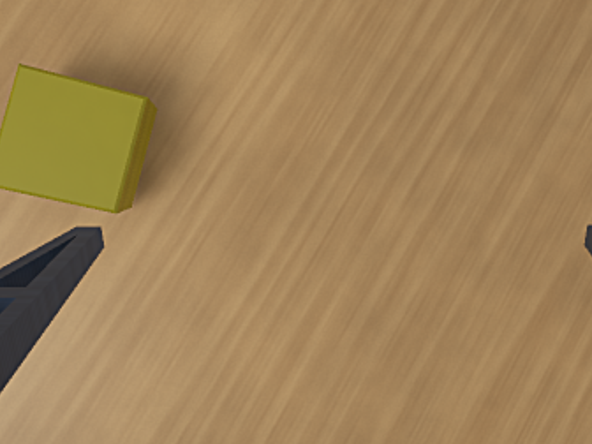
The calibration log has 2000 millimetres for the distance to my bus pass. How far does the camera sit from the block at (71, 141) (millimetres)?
200
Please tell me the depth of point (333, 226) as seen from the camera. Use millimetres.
252
